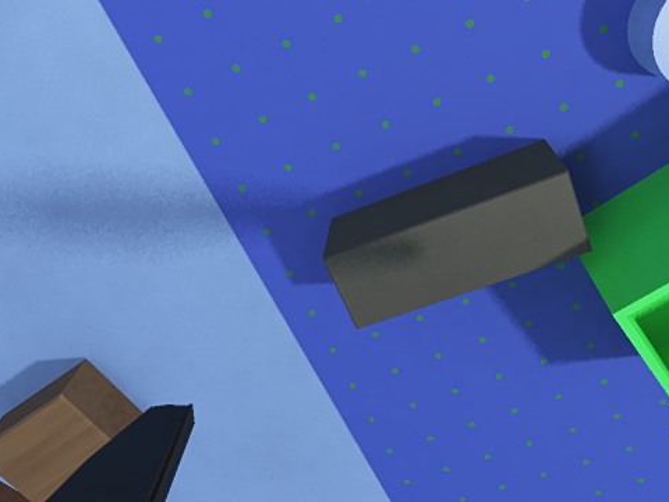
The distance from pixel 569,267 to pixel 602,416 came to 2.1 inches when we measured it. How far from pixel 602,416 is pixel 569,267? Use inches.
2.1

